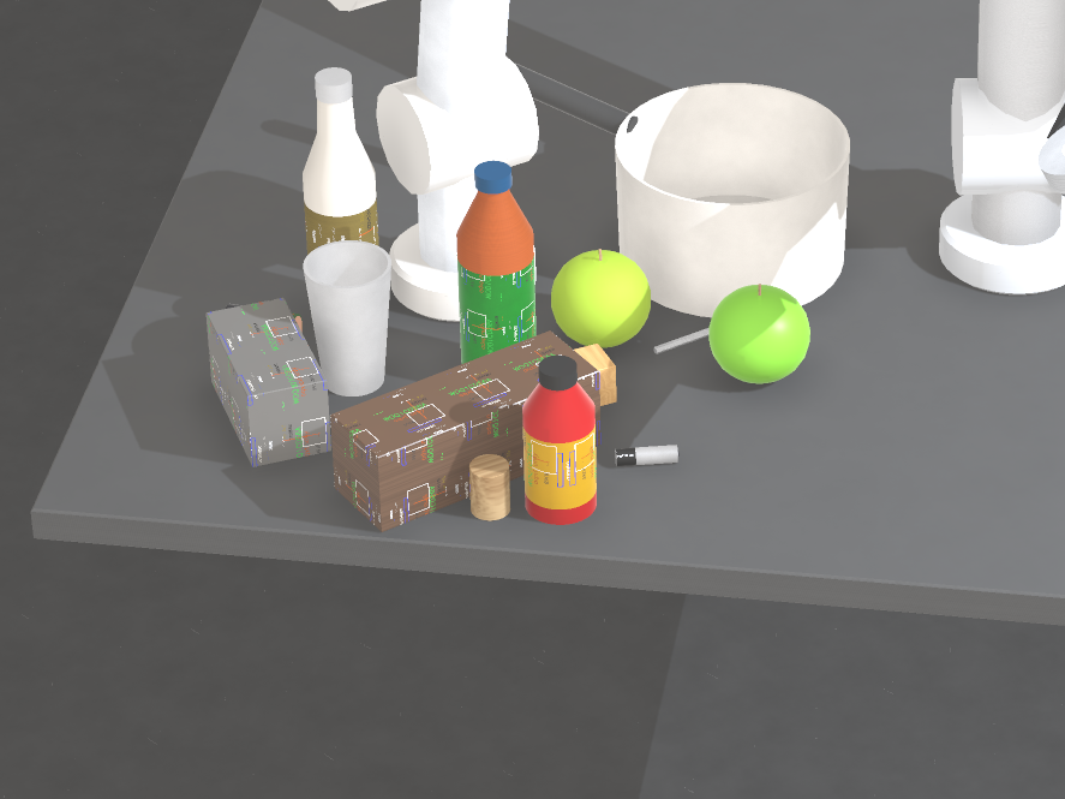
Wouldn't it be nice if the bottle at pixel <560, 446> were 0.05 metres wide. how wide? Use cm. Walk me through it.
Distance from the camera ≈ 325.6 cm
Edges: (524, 441), (595, 439)
Apparent size = √((595 − 524)² + (441 − 439)²) = 71 px
Focal length ≈ 4170 px
Physical size = distance from the camera × apparent size / focal length = 325.6 × 71 / 4170 = 5.5 cm
